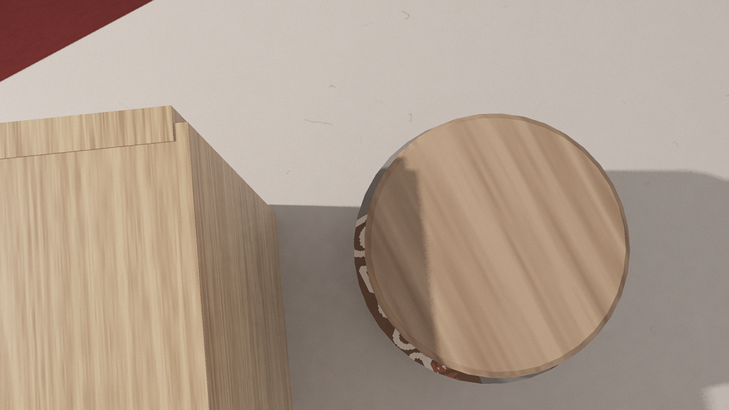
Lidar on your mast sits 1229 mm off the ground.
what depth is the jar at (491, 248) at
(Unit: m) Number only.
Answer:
0.222
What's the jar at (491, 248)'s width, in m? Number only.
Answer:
0.085
